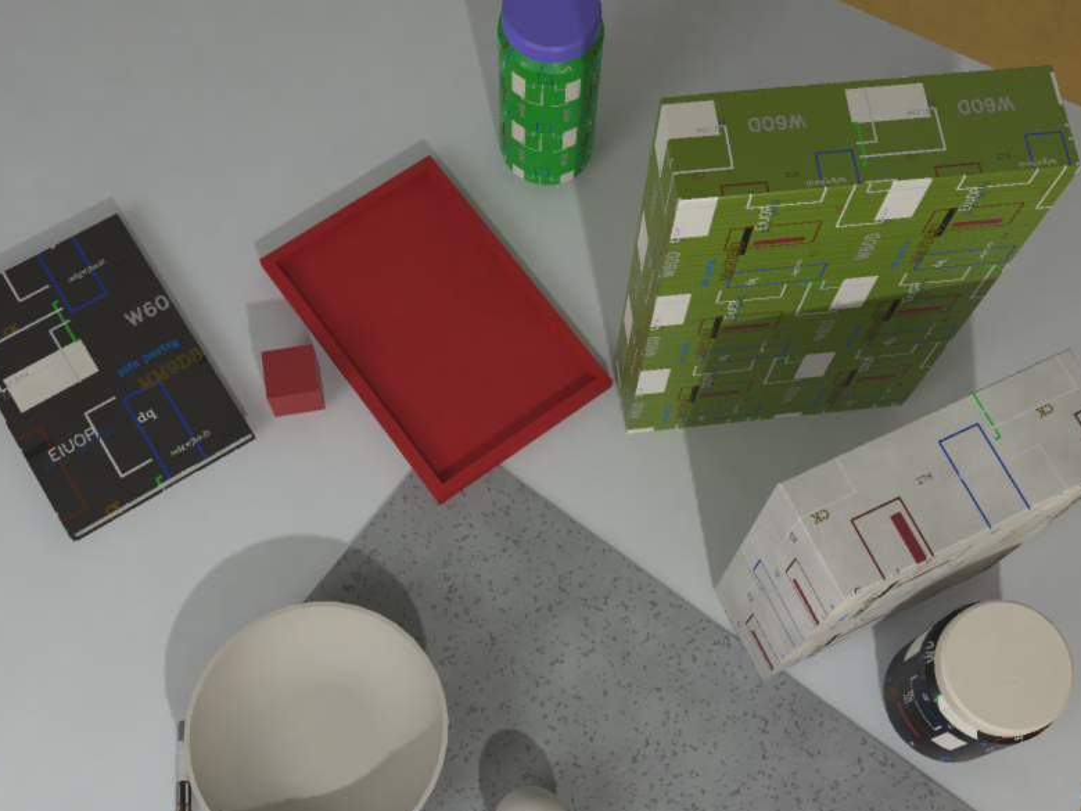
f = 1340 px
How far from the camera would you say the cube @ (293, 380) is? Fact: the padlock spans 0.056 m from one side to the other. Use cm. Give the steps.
True size: about 3.5 cm
Edge pixels: (264, 384), (321, 376)
Size in pixels = sqrt((321 - 264)^2 + (384 - 376)^2) = 58 px
Distance from the camera = focal length * true size / size in pixels = 1340 * 3.5 / 58 = 80.9 cm
